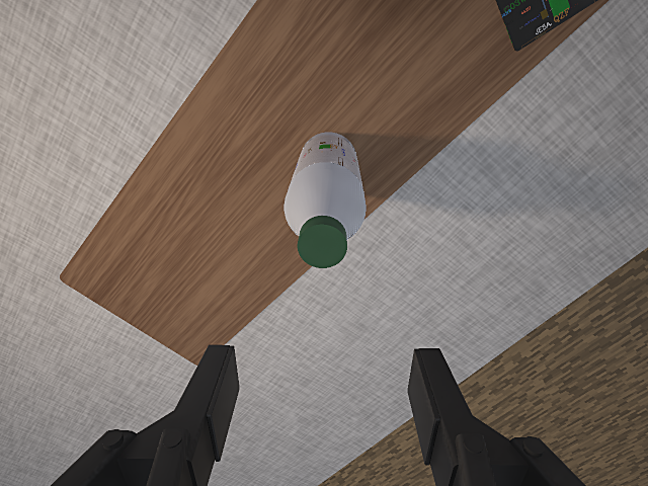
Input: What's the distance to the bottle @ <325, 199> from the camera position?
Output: Maybe 23.7 centimetres.
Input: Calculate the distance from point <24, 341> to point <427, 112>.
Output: They're about 62 centimetres apart.
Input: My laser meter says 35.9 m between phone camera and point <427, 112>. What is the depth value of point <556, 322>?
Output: I'd estimate 163.4 centimetres.
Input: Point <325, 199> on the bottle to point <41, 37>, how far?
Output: About 32.9 centimetres apart.
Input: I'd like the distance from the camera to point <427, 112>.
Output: It looks closer to 35.9 centimetres, so I'd double-check that 35.9 m.
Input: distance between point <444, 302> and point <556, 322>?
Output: I get 149.2 centimetres.
